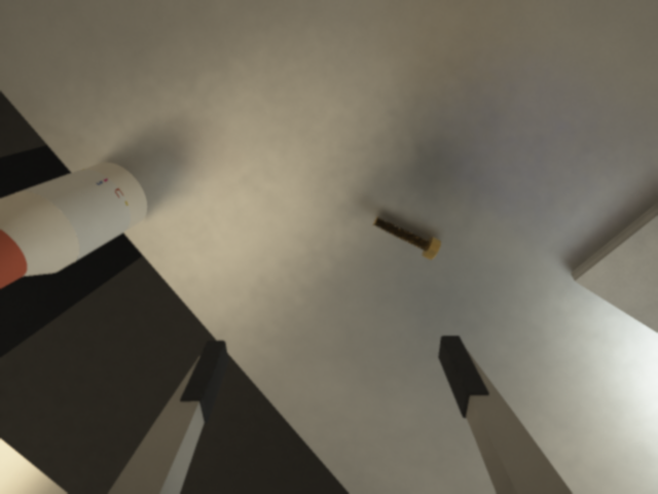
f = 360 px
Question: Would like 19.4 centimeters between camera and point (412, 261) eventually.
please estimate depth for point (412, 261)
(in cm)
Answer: 20.1

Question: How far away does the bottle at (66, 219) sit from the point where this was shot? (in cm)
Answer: 18.2

